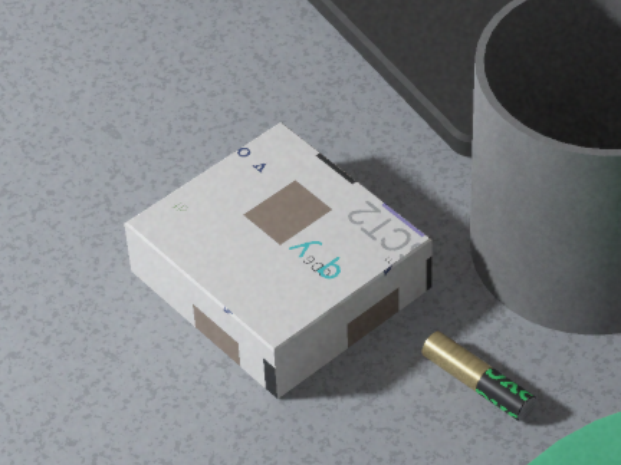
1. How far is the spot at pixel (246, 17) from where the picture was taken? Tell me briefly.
About 88.2 centimetres from the camera.
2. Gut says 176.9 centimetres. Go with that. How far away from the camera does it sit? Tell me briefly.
88.2 centimetres, roughly.
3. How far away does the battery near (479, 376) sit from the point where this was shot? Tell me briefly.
Depth: 74.1 centimetres.
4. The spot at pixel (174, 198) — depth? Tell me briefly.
It's 77.8 centimetres away.
